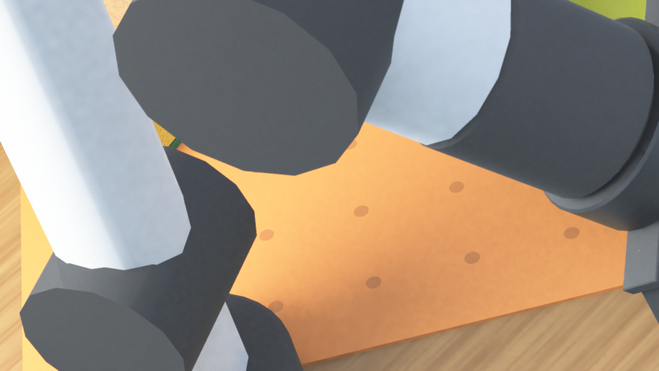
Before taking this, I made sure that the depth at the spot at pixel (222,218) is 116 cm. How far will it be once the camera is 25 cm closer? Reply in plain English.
It works out to 91 cm.
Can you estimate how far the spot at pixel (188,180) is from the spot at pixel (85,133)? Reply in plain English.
12 cm
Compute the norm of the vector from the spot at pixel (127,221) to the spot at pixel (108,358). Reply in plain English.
Straight line: 9 cm.
